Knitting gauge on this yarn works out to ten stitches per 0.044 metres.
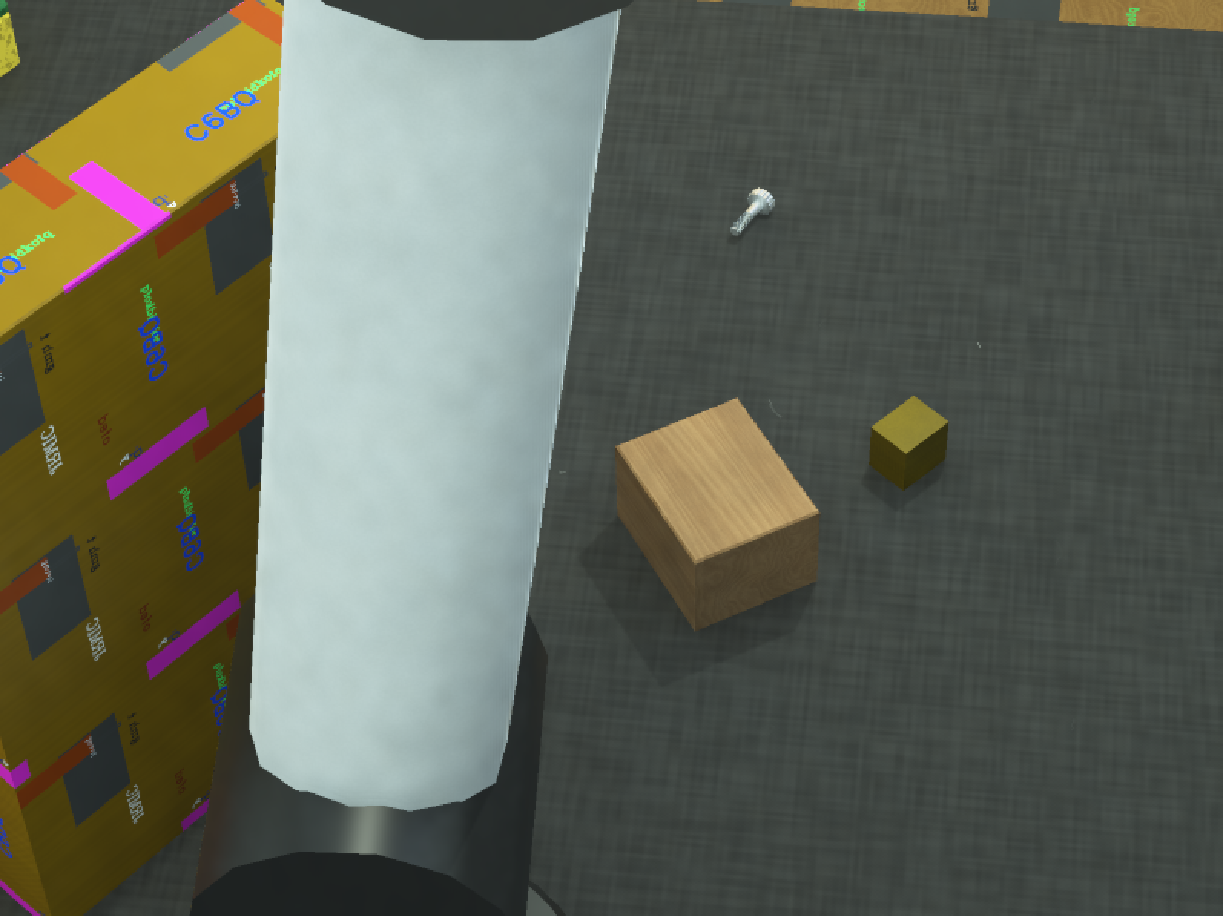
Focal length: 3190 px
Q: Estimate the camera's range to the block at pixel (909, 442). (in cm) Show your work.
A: True span ~ 3.5 cm
Edge pixels: (874, 468), (941, 417)
Span in pixels = sqrt((941 - 874)**2 + (468 - 417)**2) = 84 px
Depth = focal length * true span / span in pixels = 3190 * 3.5 / 84 = 132.9 cm
